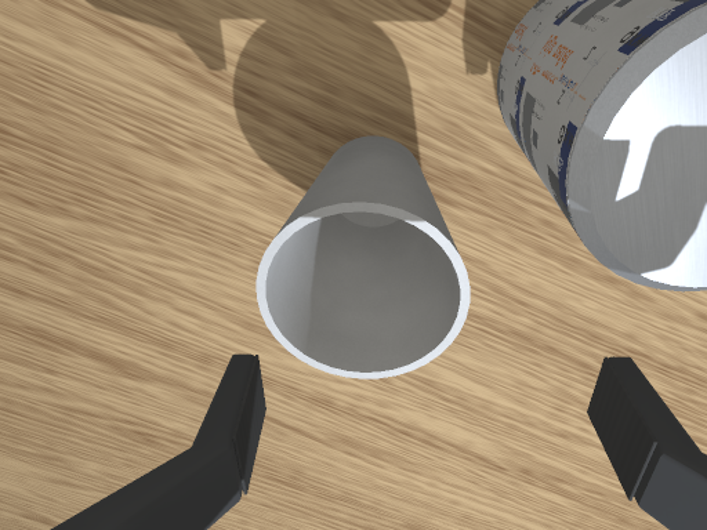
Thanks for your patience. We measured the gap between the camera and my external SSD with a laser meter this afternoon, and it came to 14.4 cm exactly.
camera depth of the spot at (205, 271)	27.4 cm
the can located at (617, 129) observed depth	11.3 cm
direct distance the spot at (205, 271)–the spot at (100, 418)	15.2 cm
